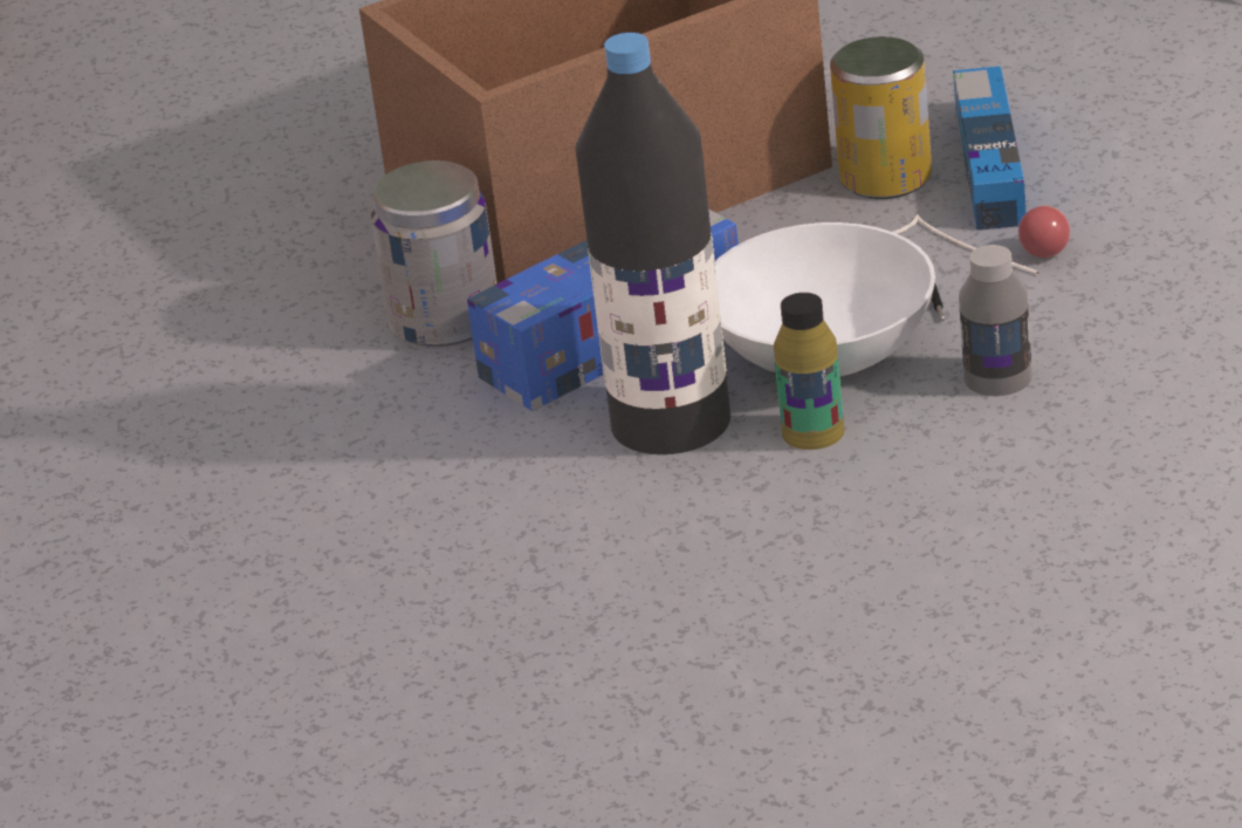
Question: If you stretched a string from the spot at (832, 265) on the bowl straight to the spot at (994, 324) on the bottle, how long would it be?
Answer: 19 centimeters

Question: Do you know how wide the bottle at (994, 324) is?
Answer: 5 centimeters

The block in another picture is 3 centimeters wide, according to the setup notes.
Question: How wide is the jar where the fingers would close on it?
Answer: 8 centimeters

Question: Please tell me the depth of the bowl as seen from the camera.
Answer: 290 centimeters

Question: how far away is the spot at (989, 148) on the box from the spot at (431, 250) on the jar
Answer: 46 centimeters

